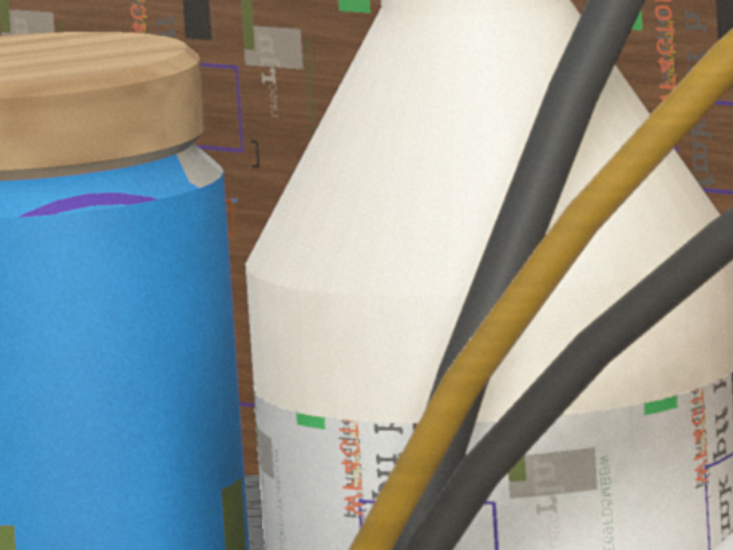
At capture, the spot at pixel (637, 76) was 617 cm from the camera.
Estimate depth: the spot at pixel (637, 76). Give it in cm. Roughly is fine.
617 cm.

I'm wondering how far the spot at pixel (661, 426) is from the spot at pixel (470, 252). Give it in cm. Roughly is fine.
Approx. 5 cm.

